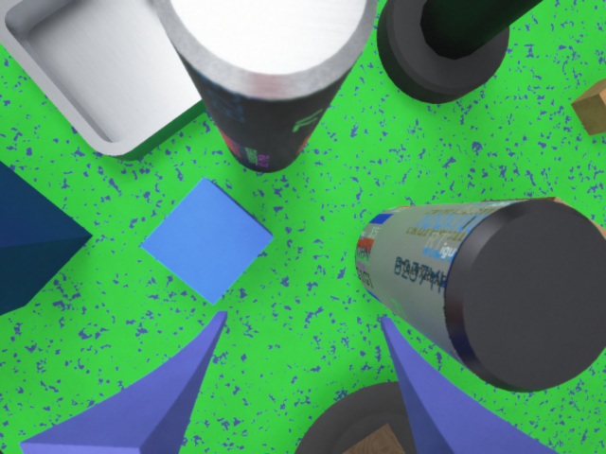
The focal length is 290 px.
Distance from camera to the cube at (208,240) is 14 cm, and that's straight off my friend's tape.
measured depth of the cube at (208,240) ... 14 cm.
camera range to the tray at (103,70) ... 17 cm.
